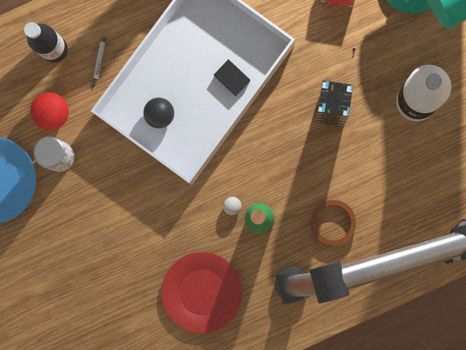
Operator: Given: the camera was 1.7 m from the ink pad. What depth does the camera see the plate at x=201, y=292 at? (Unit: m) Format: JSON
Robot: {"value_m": 2.56}
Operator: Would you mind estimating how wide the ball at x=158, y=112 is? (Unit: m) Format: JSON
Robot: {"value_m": 0.07}
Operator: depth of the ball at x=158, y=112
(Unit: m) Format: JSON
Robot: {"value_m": 2.52}
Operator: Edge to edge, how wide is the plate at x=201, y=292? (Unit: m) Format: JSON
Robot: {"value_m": 0.17}
